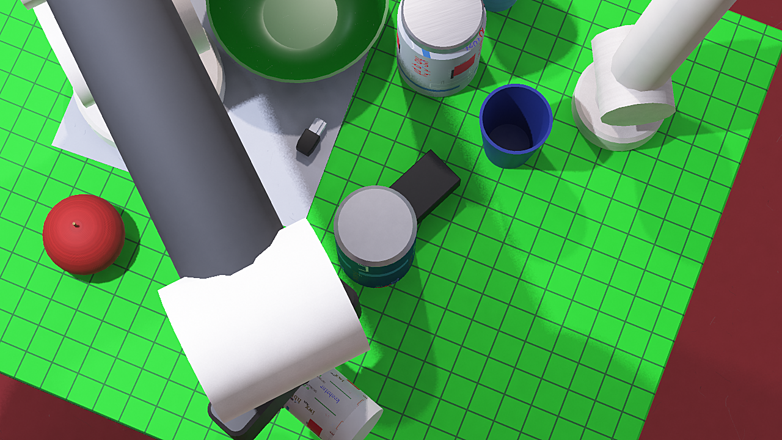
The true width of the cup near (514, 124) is 0.07 m.
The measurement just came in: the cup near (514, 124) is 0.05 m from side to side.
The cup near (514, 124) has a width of 0.05 m.
